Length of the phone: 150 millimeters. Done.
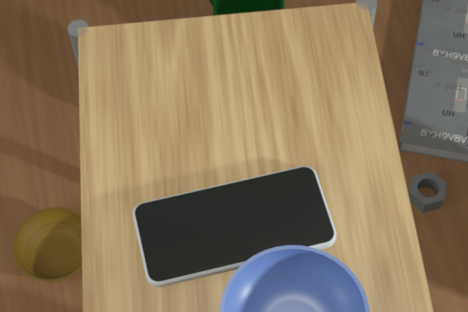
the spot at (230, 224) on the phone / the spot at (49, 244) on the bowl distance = 405 millimeters
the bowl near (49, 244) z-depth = 1093 millimeters
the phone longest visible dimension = 150 millimeters
